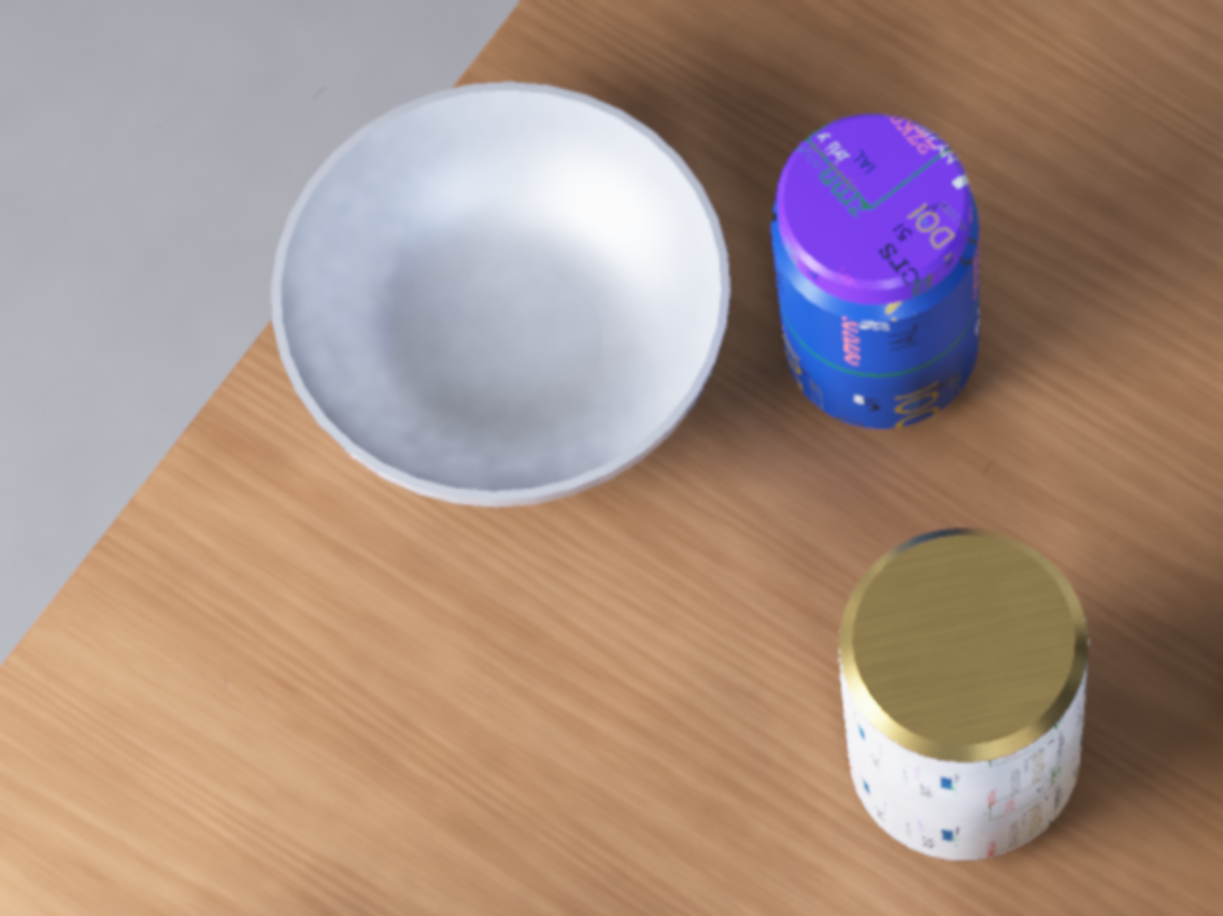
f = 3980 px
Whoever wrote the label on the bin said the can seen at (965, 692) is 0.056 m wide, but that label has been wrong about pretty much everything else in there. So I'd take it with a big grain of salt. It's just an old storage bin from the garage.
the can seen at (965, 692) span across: 0.071 m
